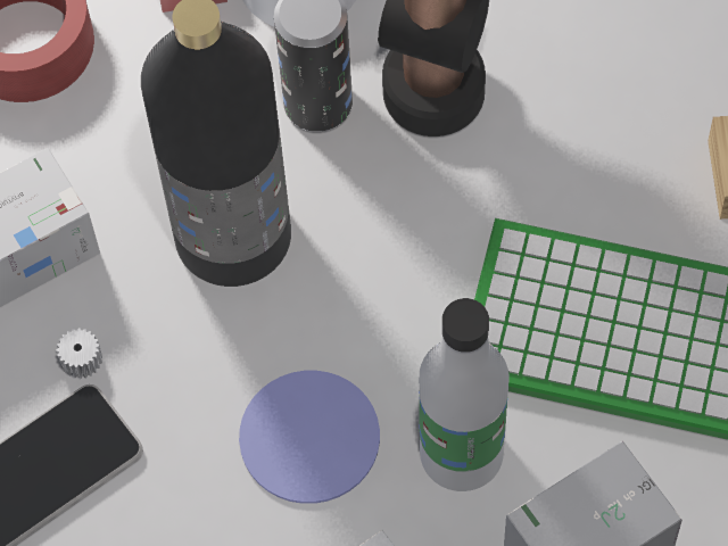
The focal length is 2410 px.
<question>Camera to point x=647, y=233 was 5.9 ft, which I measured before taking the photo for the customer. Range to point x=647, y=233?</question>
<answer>Based on your figure, 5.9 ft.</answer>
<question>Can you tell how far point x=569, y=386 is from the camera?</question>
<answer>The depth is 5.7 ft.</answer>
